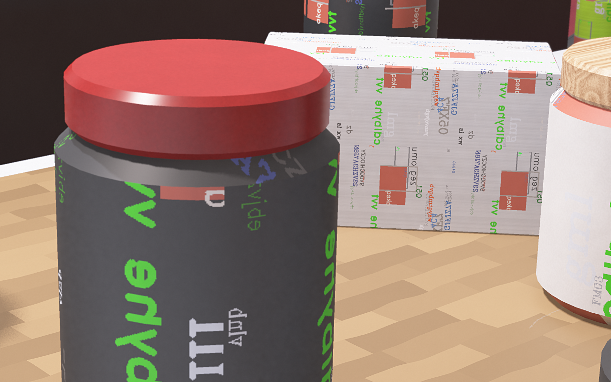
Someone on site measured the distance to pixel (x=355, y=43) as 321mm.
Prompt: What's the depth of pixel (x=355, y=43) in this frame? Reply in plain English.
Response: You said it's 321mm.

